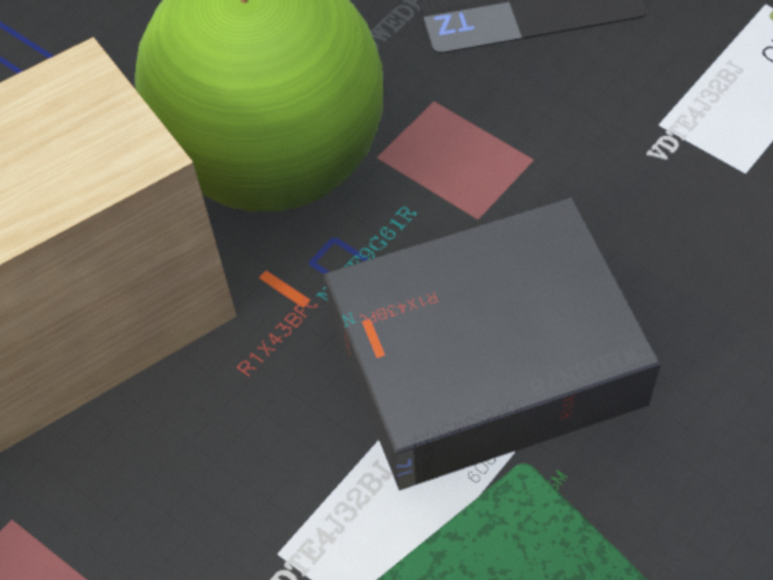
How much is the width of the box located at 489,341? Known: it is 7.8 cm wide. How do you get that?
Real size ≈ 7.8 cm, as given
Answer: 7.8 cm
